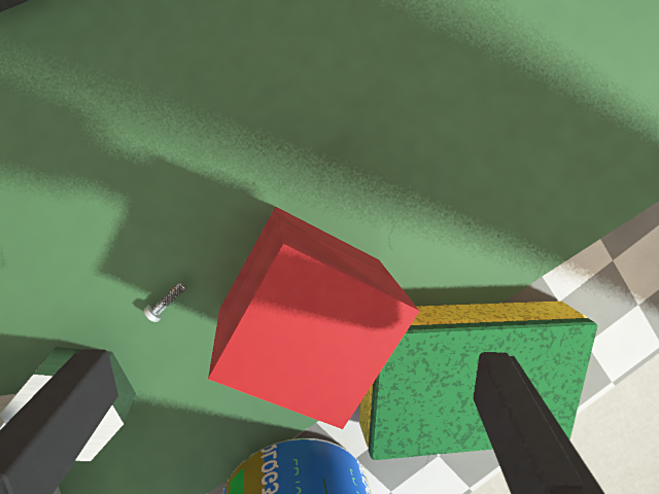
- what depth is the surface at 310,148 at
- 178 millimetres
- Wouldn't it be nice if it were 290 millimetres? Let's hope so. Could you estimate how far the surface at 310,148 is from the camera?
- 178 millimetres
